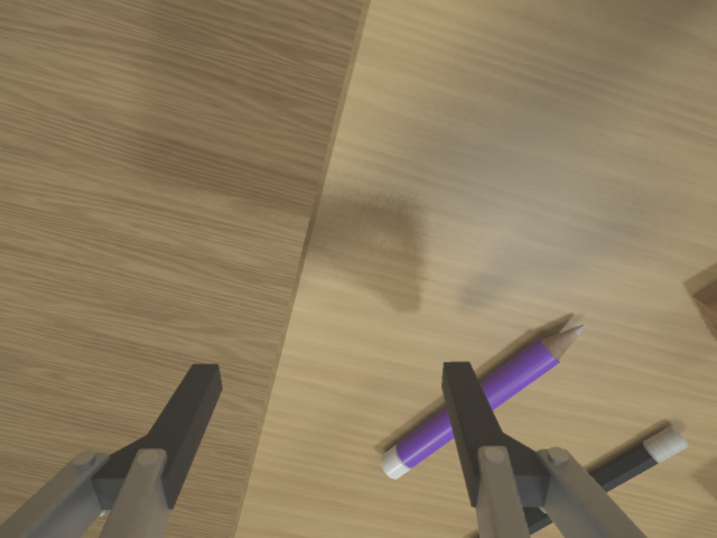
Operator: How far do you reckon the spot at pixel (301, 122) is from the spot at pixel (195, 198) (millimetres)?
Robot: Approx. 266 millimetres
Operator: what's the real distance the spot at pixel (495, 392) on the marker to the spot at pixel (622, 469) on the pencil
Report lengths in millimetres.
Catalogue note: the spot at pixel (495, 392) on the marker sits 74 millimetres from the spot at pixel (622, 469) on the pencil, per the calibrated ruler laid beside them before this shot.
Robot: 74 millimetres
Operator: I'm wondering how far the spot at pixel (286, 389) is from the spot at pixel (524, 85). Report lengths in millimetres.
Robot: Approx. 143 millimetres
